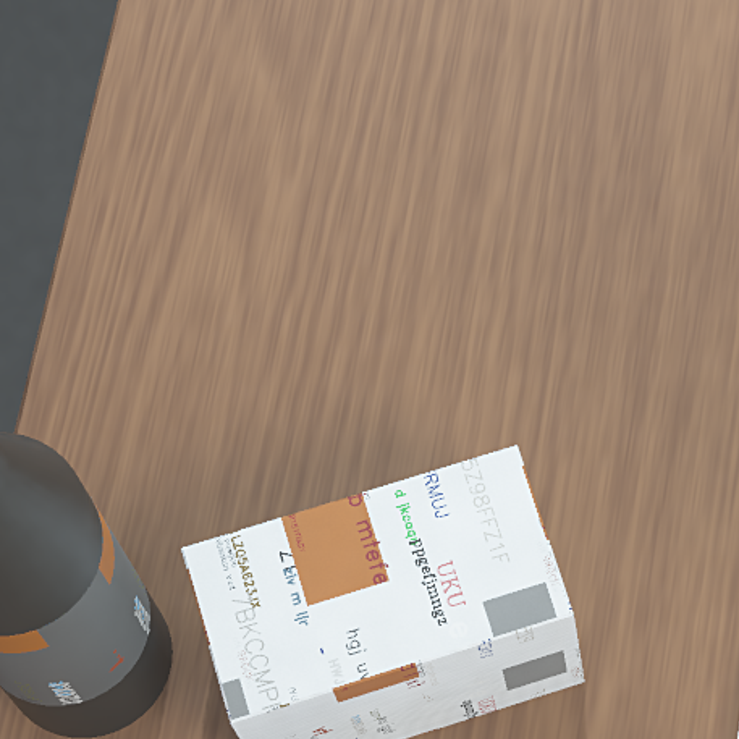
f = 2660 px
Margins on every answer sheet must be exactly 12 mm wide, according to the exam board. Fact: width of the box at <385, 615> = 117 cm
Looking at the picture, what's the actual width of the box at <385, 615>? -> It looks closer to 117 mm, so I'd double-check that 117 cm.
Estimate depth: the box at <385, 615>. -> 881 mm
